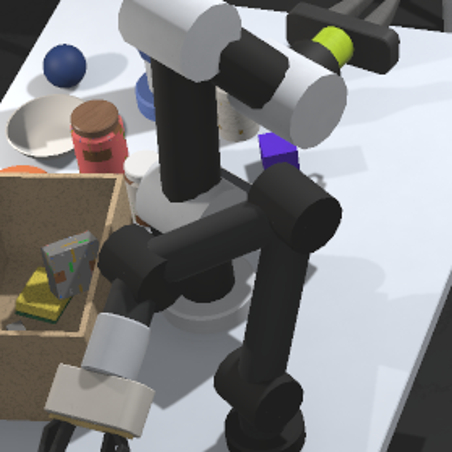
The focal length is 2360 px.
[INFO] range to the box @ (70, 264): 3.2 meters
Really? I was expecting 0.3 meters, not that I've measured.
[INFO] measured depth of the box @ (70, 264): 3.2 meters
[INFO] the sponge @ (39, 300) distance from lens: 3.2 meters
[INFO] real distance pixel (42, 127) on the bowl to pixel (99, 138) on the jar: 0.2 meters
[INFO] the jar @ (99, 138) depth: 3.3 meters
